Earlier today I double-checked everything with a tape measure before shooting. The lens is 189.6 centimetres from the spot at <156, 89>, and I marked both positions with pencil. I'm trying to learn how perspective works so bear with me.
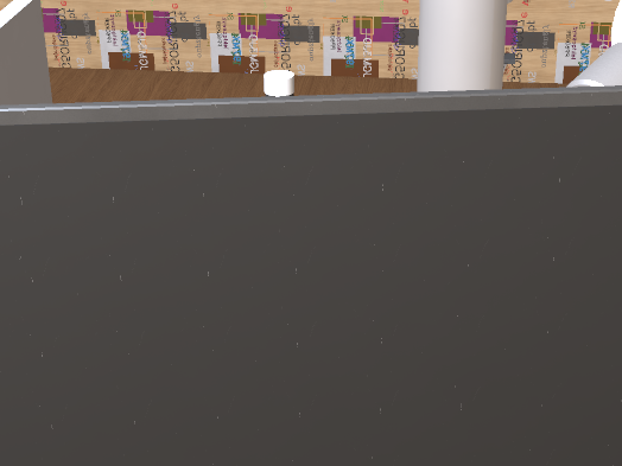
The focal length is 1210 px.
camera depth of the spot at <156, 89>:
189.6 centimetres
